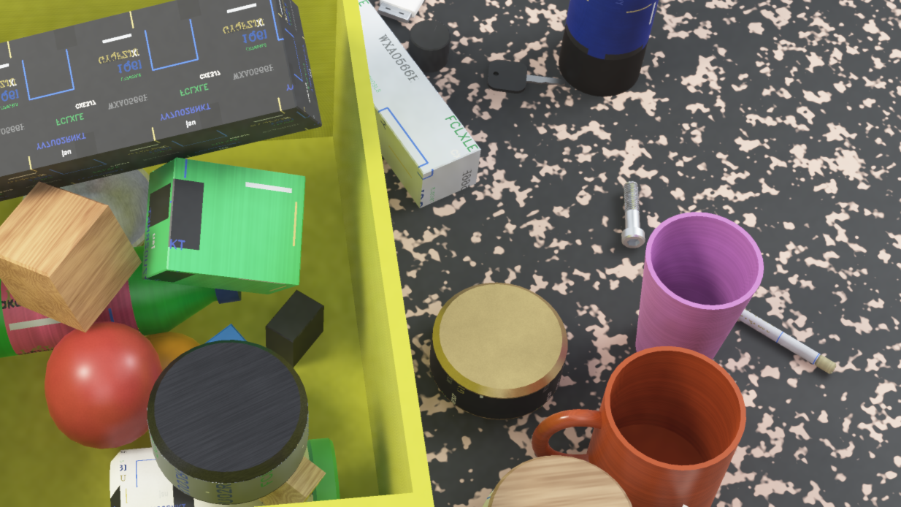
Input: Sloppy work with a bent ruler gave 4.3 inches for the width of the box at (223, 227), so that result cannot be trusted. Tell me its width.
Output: 3.6 inches.
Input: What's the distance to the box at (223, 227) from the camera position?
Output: 37.9 inches.
